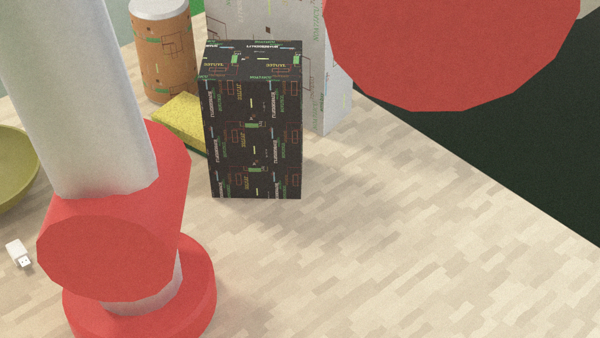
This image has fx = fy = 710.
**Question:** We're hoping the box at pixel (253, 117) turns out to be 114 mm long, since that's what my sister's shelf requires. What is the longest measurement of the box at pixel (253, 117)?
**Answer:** Somewhere around 160 mm.

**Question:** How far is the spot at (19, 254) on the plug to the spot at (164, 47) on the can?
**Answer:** It comes to 270 mm.

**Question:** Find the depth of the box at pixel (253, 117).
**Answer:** Maybe 657 mm.

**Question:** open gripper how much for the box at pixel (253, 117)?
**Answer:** Looks like 92 mm.

